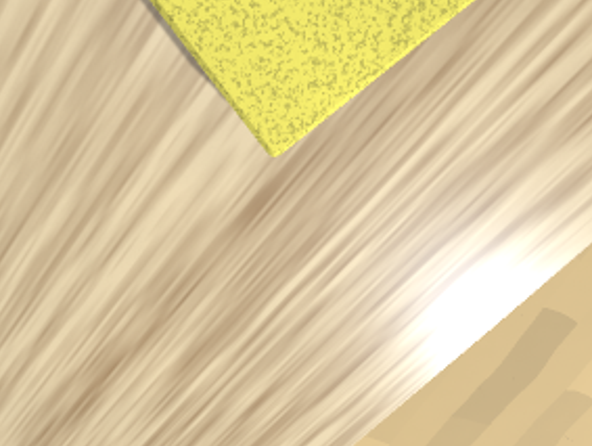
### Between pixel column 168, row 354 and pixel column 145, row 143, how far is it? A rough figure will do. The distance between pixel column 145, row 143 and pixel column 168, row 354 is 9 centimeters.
9 centimeters.

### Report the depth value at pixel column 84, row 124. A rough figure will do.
19 centimeters.

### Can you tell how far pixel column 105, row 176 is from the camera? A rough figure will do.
20 centimeters.

